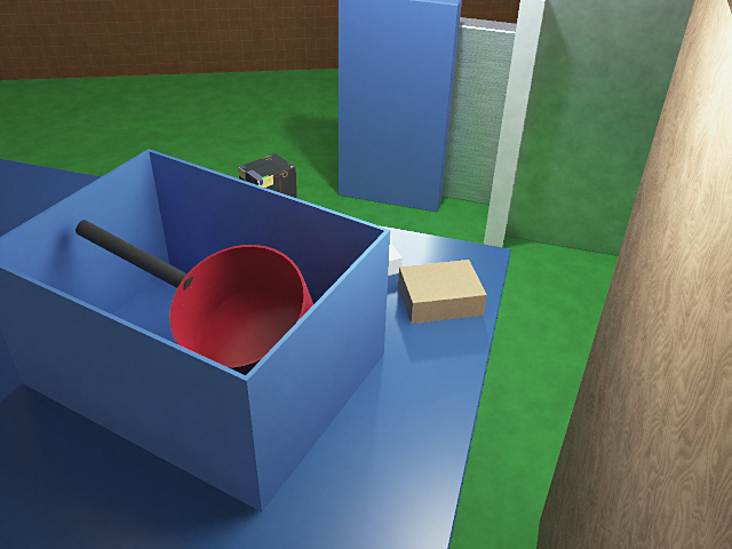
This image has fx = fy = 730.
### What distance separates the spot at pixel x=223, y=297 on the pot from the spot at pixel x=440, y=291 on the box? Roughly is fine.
33 centimeters

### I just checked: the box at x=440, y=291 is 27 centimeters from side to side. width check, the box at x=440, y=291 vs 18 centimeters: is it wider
yep

